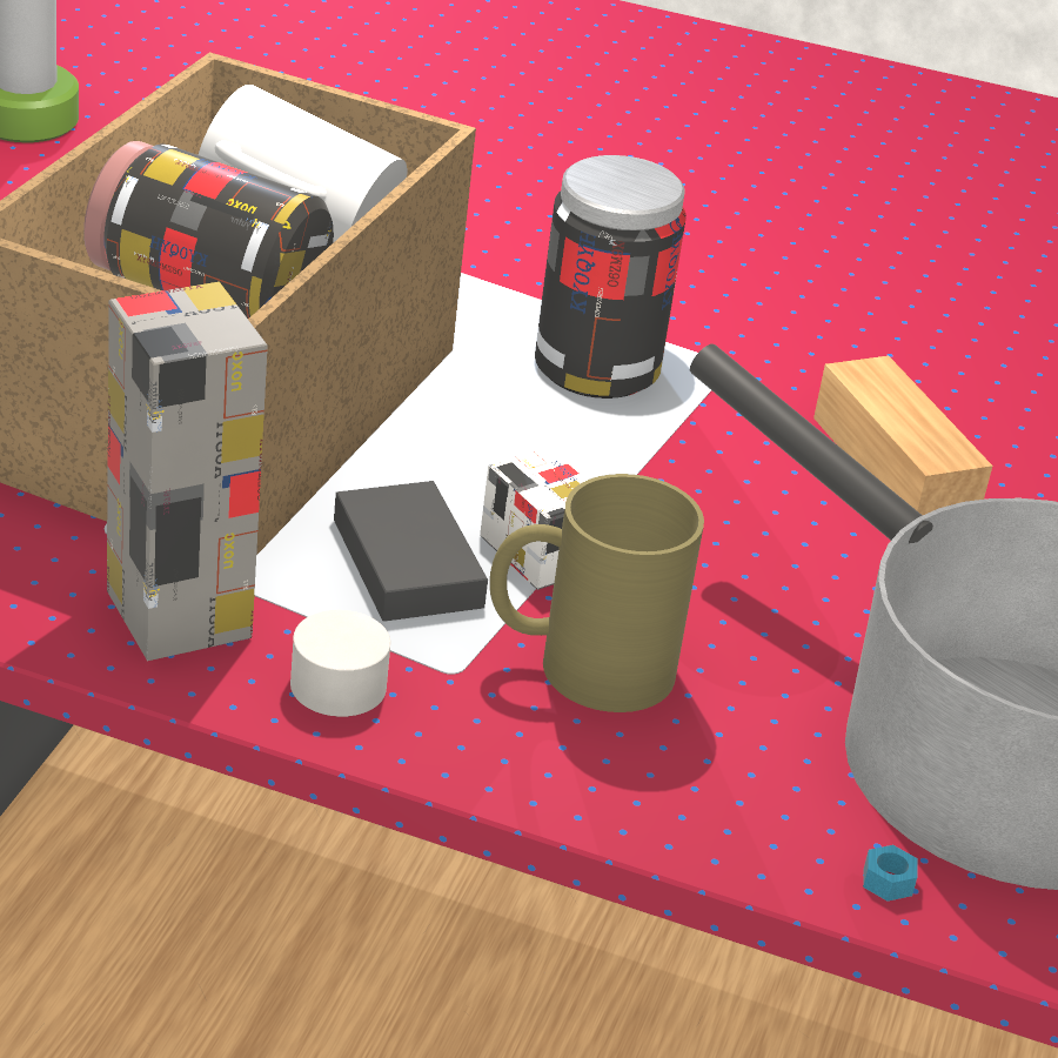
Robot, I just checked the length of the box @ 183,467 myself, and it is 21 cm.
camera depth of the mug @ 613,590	132 cm.
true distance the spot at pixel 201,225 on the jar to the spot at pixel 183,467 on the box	20 cm.
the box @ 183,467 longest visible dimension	21 cm.
